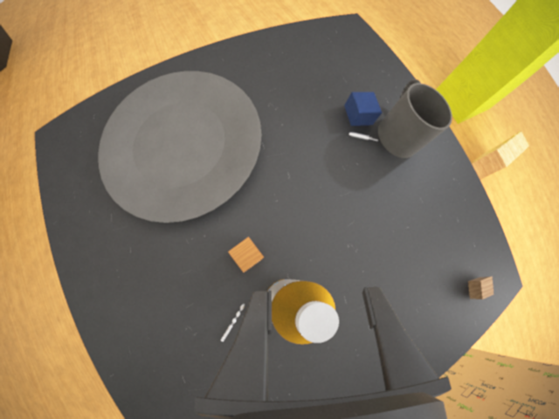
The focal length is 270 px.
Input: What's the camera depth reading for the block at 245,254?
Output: ~33.3 centimetres.
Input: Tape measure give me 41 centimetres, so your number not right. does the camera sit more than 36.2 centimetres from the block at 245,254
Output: Yes.
